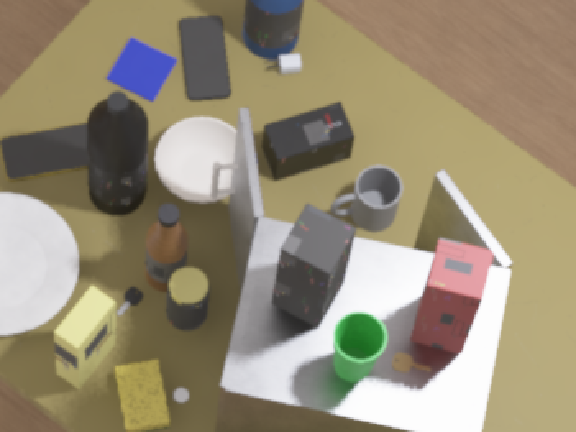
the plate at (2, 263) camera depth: 375cm
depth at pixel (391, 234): 381cm
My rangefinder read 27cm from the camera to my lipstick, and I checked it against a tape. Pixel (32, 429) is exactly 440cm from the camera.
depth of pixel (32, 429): 440cm
